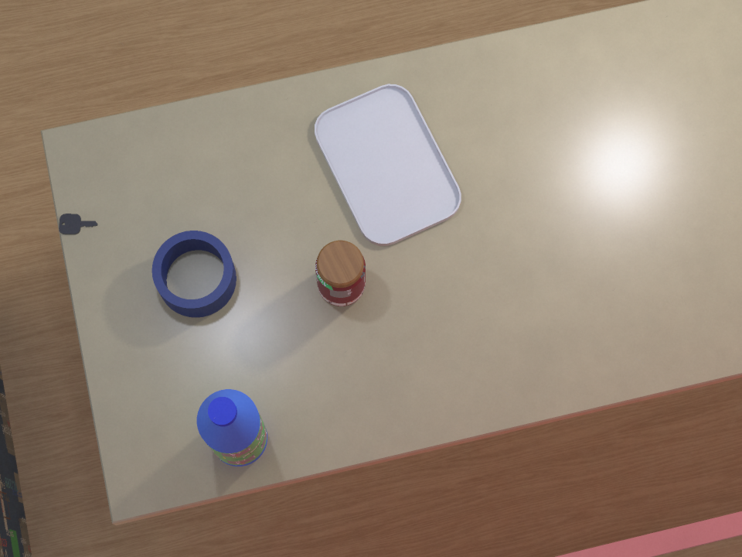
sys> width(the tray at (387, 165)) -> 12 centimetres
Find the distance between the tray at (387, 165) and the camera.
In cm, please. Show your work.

Actual size = 12.0 cm (as stated)
Endpoints: (339, 187), (434, 141)
Apparent size = √((434 − 339)² + (187 − 141)²) = 106 px
Focal length ≈ 1300 px
Depth = focal length × actual size / apparent size = 1300 × 12.0 / 106 = 147.2 cm
